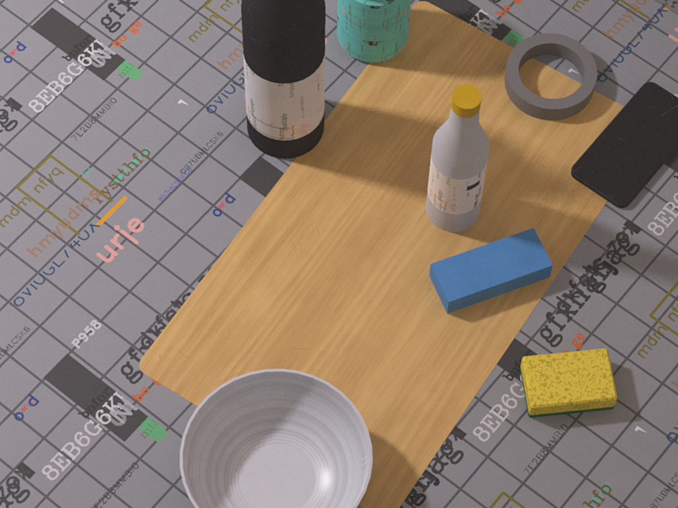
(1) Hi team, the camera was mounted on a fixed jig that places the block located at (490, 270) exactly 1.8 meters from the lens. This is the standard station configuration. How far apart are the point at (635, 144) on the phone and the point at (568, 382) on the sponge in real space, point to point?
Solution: 0.26 meters.
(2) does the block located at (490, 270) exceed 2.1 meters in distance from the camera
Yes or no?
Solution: No.
